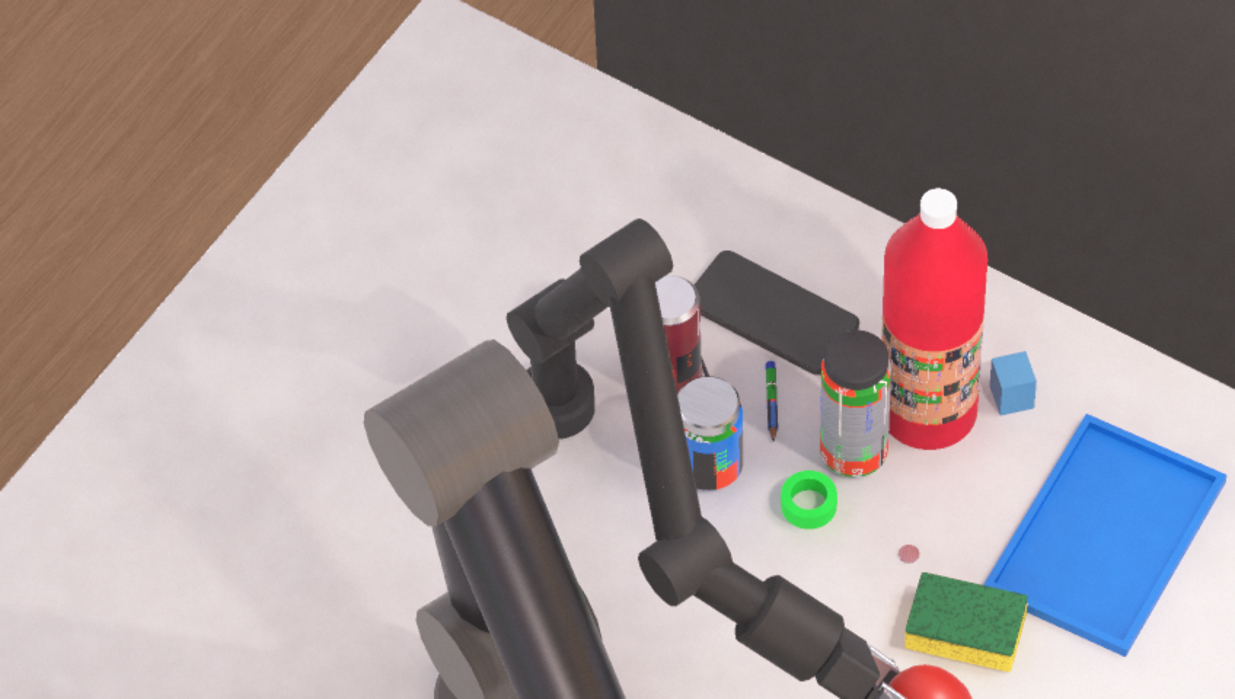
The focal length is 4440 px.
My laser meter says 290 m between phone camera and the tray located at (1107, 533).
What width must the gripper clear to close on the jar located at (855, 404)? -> 0.06 m
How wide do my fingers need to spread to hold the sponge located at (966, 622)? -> 0.07 m
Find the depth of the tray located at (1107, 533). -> I think there's been a mix-up: it looks like 3.89 m, not 290 m.
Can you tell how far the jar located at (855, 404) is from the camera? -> 3.83 m
